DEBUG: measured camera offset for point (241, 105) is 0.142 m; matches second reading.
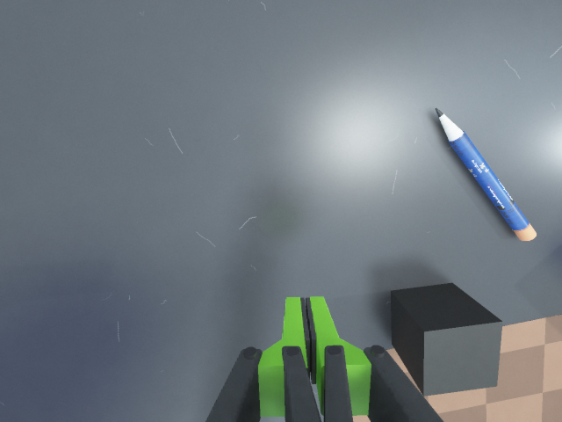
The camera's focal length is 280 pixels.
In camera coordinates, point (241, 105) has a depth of 0.142 m.
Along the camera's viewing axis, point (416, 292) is 0.166 m out.
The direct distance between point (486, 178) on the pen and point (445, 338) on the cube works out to 0.084 m.
